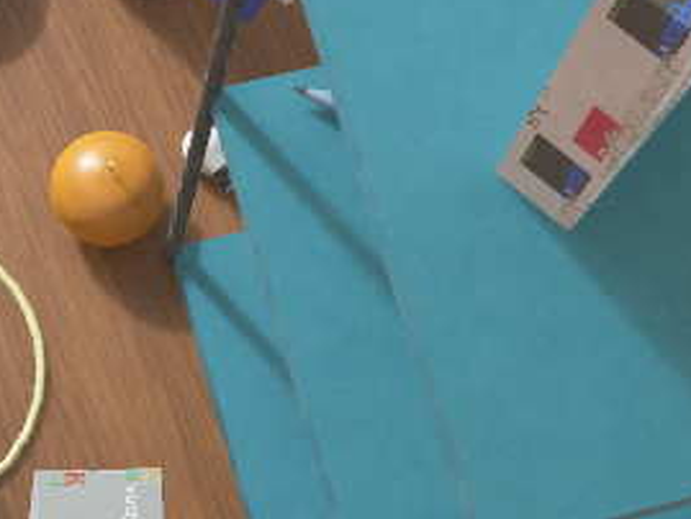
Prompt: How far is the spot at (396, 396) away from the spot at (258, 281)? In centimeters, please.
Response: Approximately 26.8 cm

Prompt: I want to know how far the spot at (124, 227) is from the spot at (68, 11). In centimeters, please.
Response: Approximately 15.9 cm

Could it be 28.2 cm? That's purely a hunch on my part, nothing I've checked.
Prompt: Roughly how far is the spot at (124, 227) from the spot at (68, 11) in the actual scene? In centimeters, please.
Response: Approximately 15.9 cm

